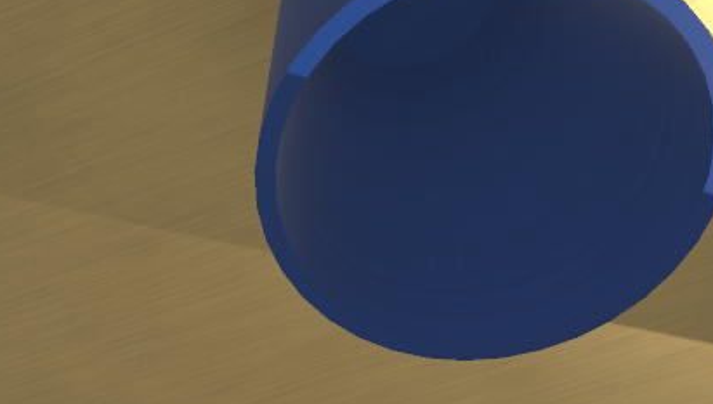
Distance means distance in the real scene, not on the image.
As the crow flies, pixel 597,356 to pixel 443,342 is 13.1 cm.
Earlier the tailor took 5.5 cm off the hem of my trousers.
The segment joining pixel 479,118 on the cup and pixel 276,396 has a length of 10.7 cm.
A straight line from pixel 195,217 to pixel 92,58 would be 4.7 cm long.
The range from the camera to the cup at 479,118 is 22.7 cm.
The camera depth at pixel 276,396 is 29.7 cm.
